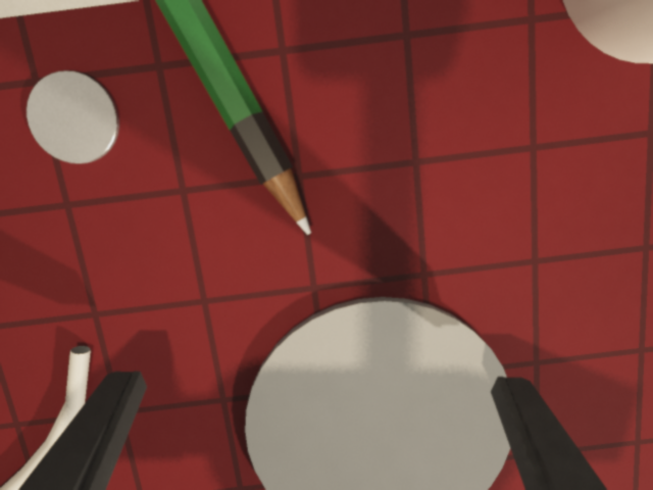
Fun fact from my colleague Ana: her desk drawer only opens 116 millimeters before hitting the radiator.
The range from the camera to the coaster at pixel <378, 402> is 132 millimeters.
